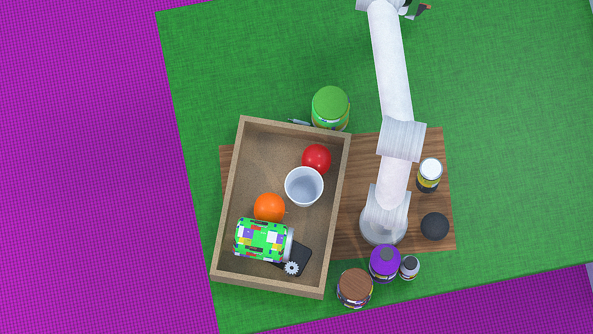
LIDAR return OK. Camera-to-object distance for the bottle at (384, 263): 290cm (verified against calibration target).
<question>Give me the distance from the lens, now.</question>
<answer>290cm.</answer>
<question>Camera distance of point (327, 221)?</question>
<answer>Approx. 304cm.</answer>
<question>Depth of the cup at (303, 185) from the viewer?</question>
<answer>Approx. 305cm.</answer>
